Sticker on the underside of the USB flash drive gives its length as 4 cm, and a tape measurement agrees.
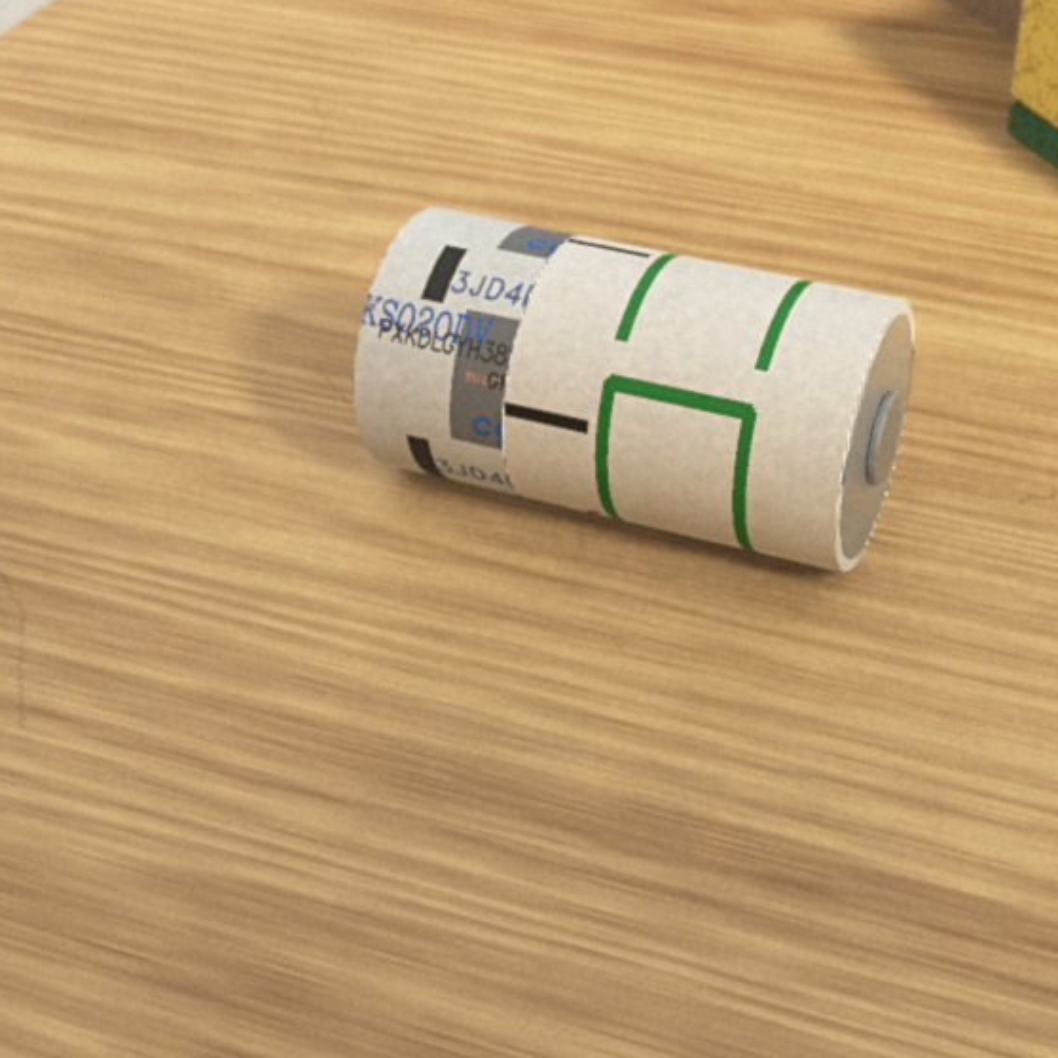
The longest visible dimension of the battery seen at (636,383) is 6.5 cm.
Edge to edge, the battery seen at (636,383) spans 3.2 cm.
